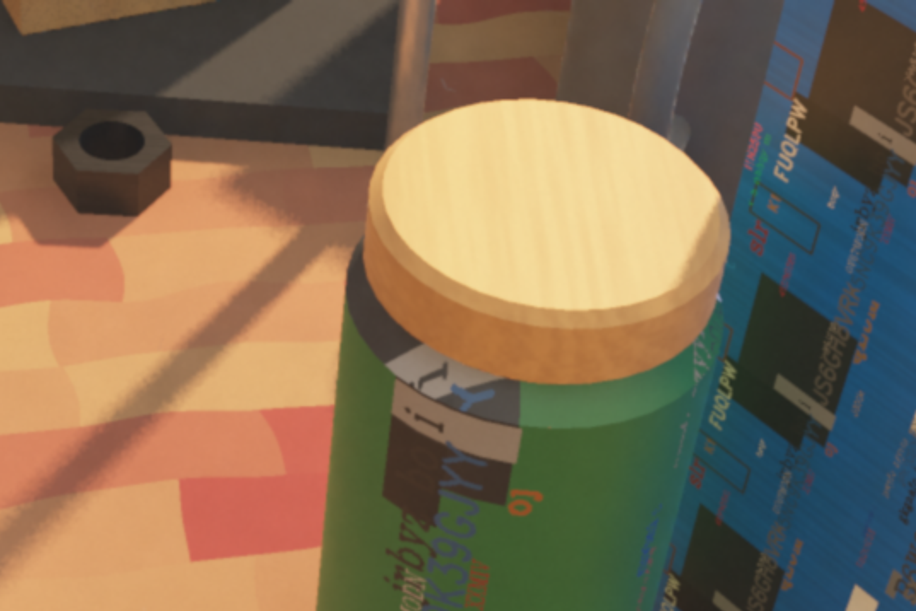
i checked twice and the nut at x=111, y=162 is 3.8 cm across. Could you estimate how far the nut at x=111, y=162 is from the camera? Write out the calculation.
Real size ≈ 3.8 cm (given)
Endpoints: (53, 162), (171, 162)
Apparent size = 171 - 53 = 118 px
Focal length ≈ 2100 px
Depth = focal length · real size / apparent size = 2100 · 3.8 / 118 = 67.6 cm
